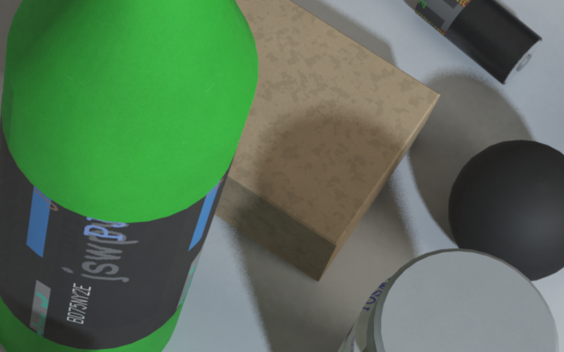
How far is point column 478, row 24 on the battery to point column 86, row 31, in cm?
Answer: ~30cm.
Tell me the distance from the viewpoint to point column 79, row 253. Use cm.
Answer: ~58.2cm.
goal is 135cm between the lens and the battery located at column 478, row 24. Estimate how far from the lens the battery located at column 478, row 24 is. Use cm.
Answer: ~76.7cm.
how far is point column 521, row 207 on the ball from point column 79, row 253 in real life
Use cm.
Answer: ~19.5cm.
